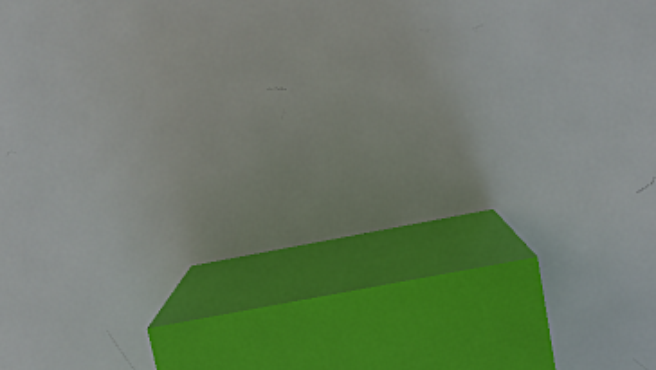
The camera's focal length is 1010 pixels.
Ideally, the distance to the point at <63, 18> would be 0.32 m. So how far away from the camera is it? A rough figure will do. 0.33 m.
